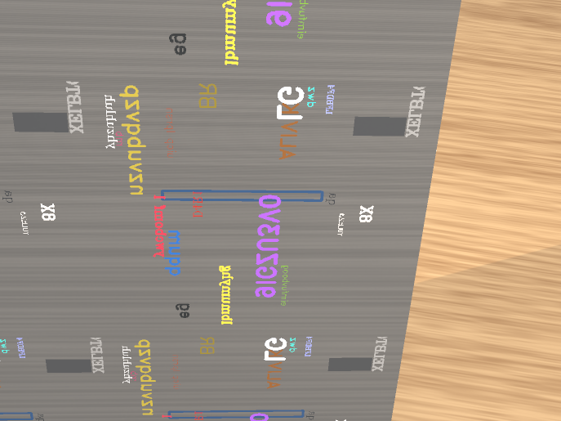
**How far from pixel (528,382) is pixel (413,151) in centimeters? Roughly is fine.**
20 centimeters

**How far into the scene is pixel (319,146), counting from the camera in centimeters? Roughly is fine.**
27 centimeters

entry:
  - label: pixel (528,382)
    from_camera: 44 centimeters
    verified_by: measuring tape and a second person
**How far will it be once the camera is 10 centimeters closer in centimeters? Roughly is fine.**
34 centimeters

